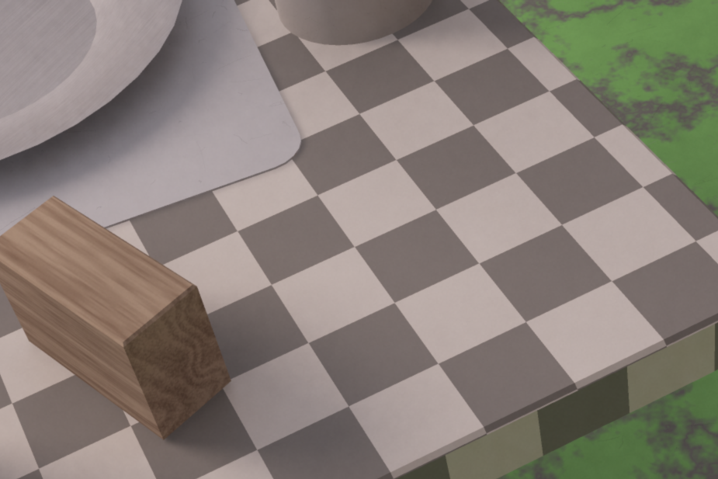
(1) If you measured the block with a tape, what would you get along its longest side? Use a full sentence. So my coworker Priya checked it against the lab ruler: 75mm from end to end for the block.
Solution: The true length of the block, not its pixel size, is 75mm.
